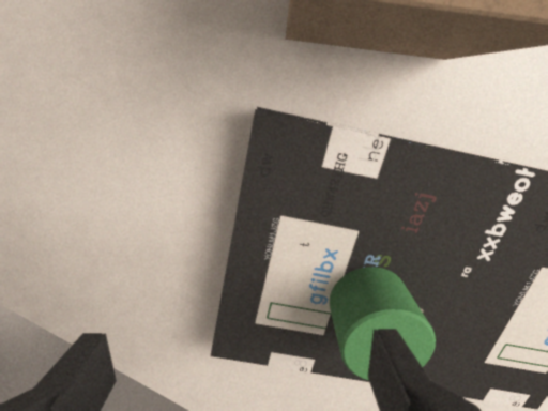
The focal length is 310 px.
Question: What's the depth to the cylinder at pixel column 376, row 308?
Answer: Looks like 13.8 cm.

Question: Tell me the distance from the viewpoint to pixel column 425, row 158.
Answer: About 14.8 cm from the camera.

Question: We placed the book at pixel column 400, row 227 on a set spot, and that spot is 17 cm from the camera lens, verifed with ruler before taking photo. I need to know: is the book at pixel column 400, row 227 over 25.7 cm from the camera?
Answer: No.

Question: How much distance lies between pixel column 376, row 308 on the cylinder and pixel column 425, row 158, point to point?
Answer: It comes to 7.7 cm.

